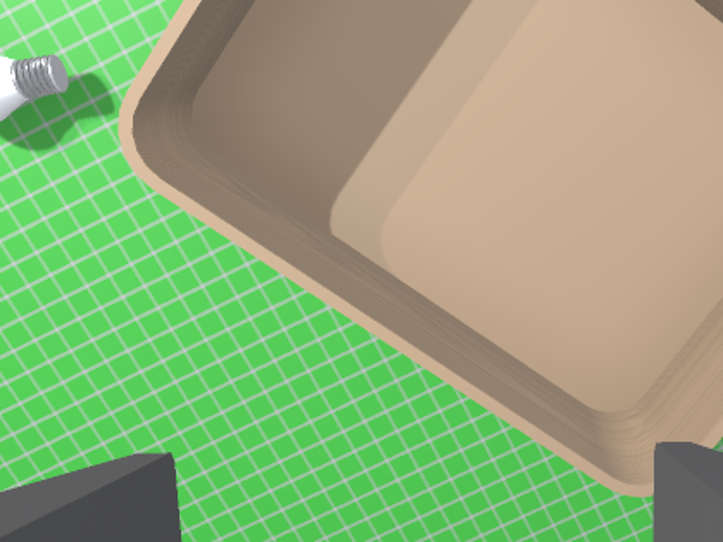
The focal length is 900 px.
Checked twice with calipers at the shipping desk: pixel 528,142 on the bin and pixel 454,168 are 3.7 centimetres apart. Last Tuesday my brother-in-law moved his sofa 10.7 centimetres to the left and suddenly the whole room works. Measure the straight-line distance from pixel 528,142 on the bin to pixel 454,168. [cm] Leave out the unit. 3.7
